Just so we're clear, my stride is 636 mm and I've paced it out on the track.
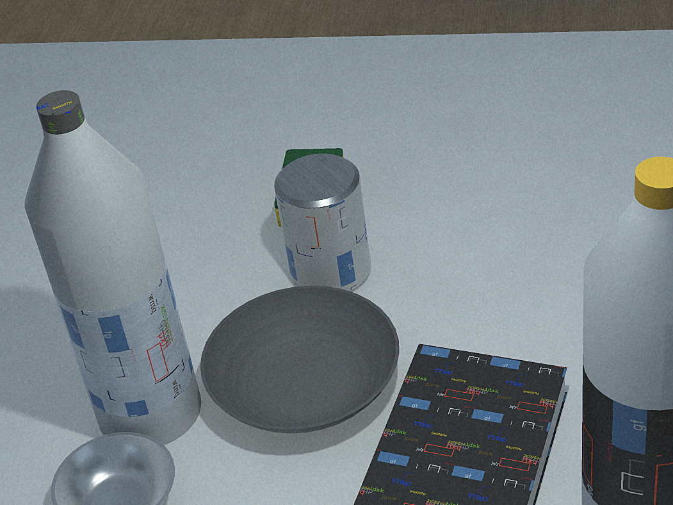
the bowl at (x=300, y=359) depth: 1139 mm
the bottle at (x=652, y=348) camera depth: 821 mm
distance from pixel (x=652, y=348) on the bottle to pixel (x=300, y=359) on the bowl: 389 mm
